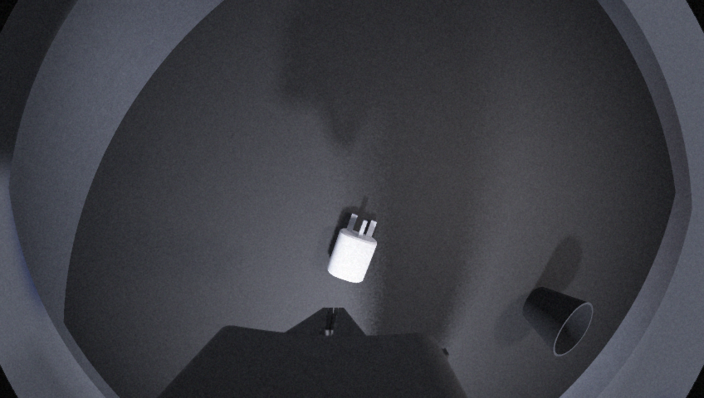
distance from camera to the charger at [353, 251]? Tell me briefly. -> Roughly 23.6 centimeters from the viewpoint.
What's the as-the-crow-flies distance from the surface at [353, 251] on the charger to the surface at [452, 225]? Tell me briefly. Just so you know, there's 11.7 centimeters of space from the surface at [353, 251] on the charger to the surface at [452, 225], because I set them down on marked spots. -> According to the information above, 11.7 centimeters.
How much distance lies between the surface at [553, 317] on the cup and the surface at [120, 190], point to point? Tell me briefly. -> Straight line: 61.9 centimeters.
